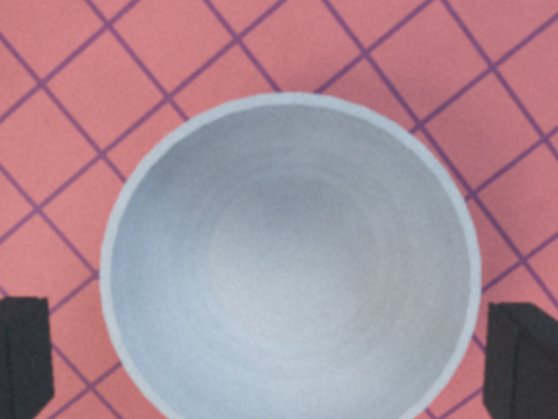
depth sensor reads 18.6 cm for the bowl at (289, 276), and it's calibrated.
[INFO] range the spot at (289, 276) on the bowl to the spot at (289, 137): 4.2 cm
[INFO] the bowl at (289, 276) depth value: 18.6 cm
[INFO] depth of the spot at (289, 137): 16.9 cm
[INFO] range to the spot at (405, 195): 16.9 cm
